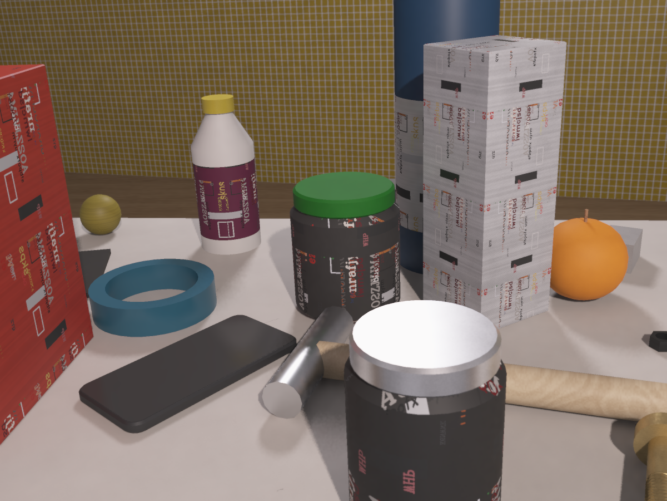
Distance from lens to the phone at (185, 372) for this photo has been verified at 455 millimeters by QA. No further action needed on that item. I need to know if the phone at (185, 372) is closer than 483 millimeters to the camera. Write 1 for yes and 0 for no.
1
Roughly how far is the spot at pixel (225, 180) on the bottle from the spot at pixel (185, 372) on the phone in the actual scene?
215 millimeters
